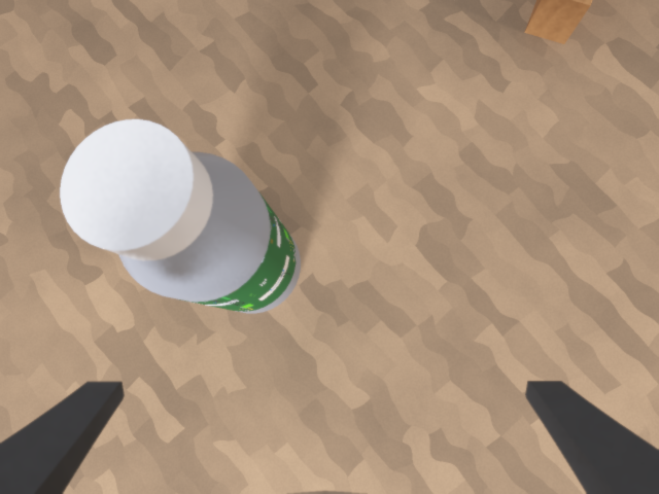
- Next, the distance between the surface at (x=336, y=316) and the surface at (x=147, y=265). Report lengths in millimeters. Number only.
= 105
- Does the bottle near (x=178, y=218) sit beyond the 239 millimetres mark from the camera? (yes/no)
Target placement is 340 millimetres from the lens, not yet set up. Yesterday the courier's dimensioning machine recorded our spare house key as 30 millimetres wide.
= No
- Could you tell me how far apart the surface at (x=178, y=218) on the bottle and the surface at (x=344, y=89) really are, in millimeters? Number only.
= 152
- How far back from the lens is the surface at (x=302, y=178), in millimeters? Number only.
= 218
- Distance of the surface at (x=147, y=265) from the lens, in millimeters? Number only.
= 115
